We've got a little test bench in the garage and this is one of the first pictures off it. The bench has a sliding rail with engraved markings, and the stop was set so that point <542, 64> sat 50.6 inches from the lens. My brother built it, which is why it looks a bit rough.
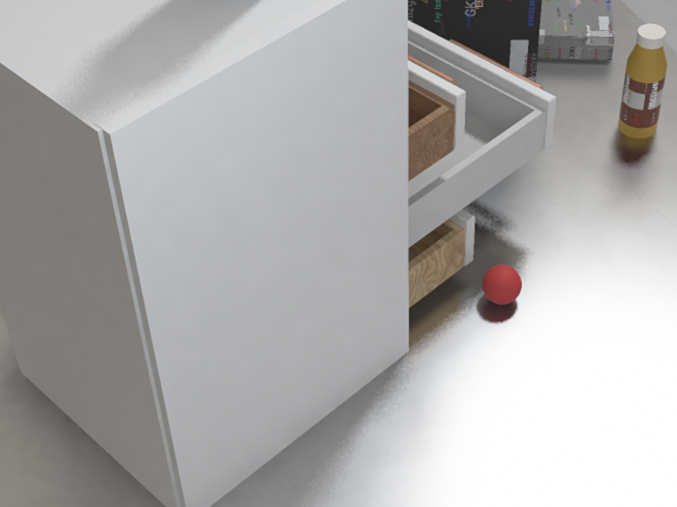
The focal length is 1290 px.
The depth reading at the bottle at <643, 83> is 45.4 inches.
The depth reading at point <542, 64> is 50.6 inches.
